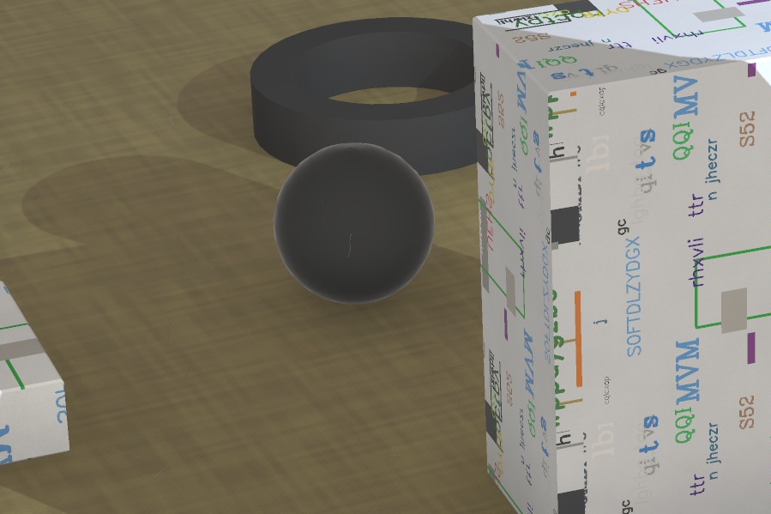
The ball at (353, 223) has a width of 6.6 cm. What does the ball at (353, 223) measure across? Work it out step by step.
Real span ~ 6.6 cm (given)
Answer: 6.6 cm
